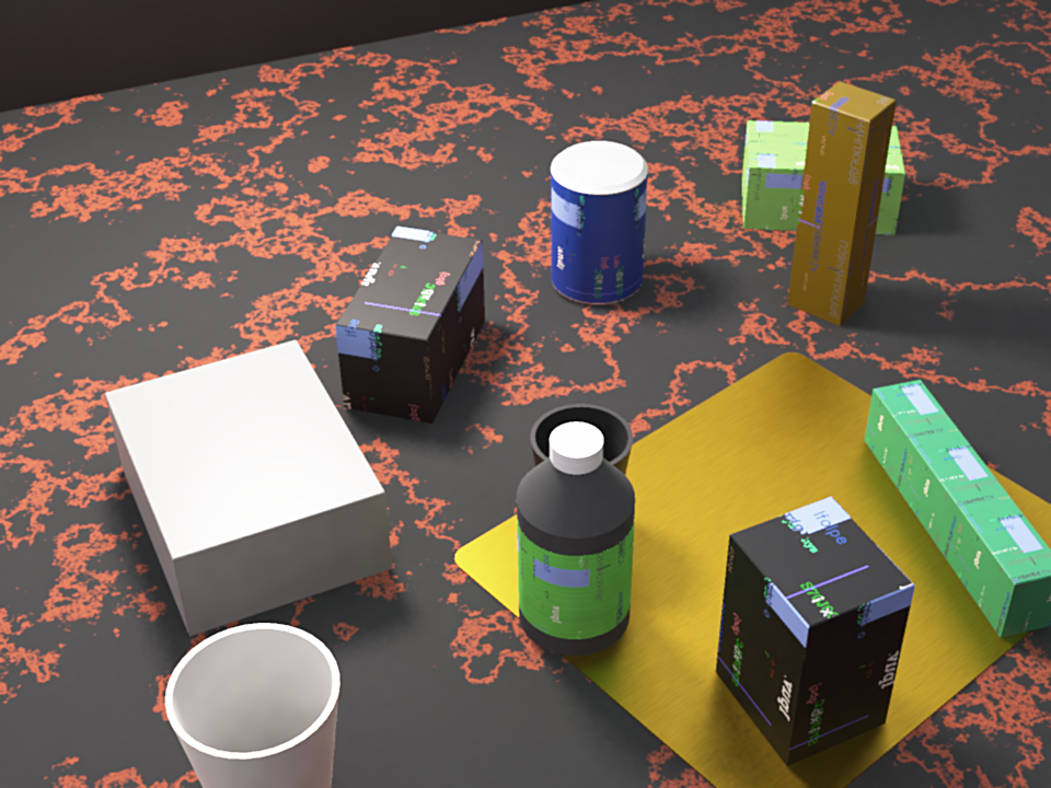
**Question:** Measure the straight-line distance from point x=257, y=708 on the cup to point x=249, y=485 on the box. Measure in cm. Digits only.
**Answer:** 15.8

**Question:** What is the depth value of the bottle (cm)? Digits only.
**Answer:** 88.2

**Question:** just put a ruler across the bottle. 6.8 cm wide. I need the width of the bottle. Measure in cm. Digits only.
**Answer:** 6.8

